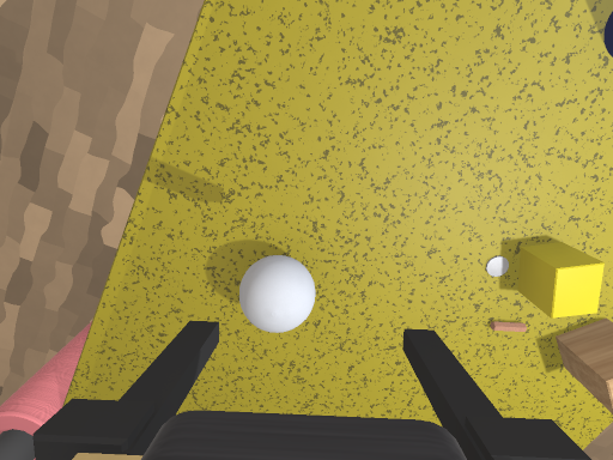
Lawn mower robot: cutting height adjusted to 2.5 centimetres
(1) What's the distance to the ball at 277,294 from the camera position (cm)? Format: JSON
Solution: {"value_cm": 26}
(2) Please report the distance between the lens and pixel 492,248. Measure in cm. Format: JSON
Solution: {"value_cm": 31.4}
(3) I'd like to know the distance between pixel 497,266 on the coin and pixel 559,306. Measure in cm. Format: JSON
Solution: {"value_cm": 5.7}
